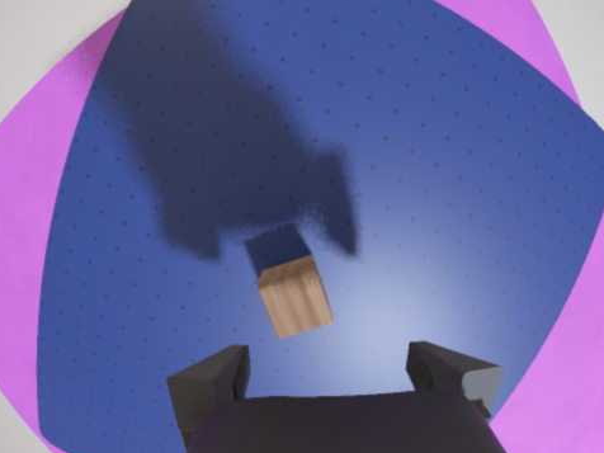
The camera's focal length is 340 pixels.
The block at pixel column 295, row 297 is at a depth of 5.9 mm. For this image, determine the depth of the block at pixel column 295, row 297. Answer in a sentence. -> About 157 mm, going by the photo. Is 5.9 mm a typo?
